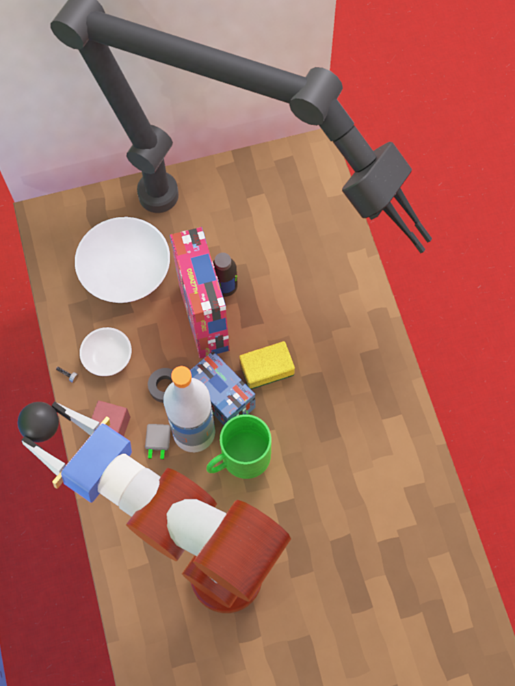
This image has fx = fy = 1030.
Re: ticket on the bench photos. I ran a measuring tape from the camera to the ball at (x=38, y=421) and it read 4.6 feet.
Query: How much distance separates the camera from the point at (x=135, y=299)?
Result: 5.6 feet.
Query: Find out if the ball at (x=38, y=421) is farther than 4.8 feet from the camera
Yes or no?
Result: No.
